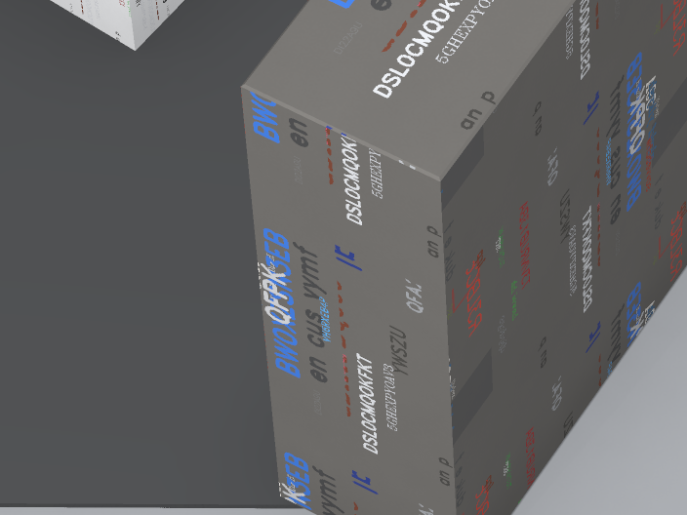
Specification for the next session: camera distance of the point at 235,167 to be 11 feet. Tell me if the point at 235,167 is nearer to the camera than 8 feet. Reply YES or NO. YES
